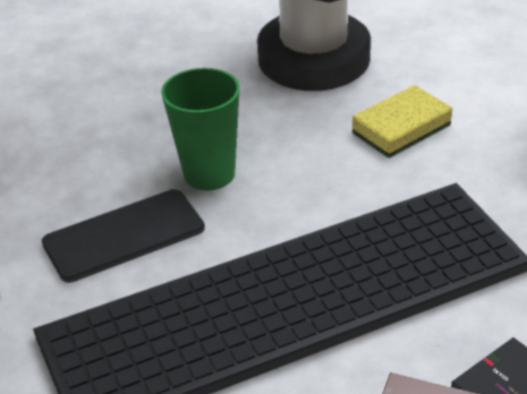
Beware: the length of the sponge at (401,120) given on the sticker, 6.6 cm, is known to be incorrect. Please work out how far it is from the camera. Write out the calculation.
True span ≈ 9.9 cm
Edge pixels: (363, 140), (442, 101)
Apparent span = √((442 - 363)² + (140 - 101)²) = 88 px
Focal length ≈ 990 px
Depth = focal length × true span / apparent span = 990 × 9.9 / 88 = 111.4 cm
